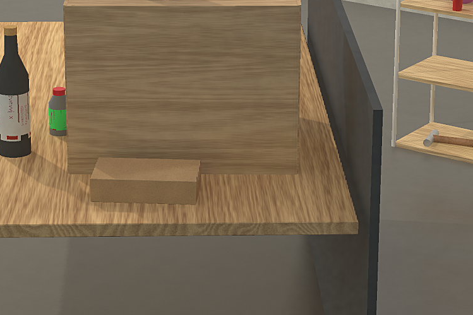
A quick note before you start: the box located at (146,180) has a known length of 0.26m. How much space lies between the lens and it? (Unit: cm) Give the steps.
Real size = 26.0 cm, as given
Edges: (90, 179), (200, 182)
Size in the image = sqrt((200 - 90)^2 + (182 - 179)^2) = 110 px
Focal length: about 1760 px
Depth = focal length * real size / size in the image = 1760 * 26.0 / 110 = 416.0 cm
